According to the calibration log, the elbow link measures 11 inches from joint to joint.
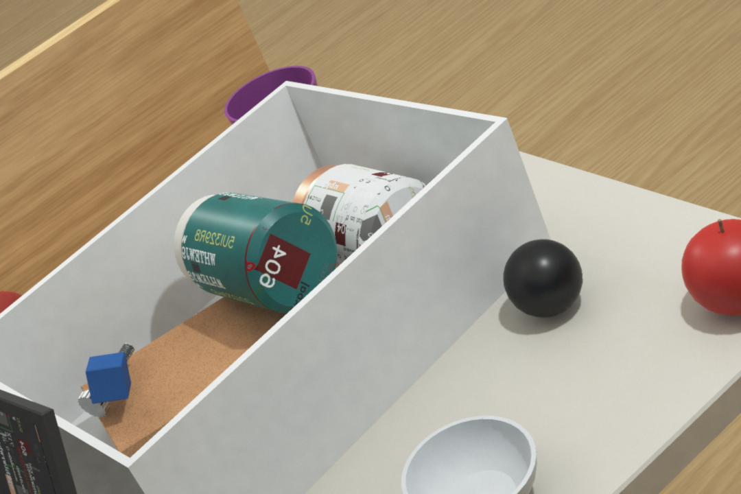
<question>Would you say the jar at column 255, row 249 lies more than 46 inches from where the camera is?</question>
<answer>Nope</answer>
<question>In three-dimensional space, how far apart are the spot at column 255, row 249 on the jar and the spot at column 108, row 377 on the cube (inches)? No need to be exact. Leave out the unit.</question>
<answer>6</answer>
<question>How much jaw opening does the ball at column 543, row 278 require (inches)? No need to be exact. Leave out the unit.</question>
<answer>2</answer>
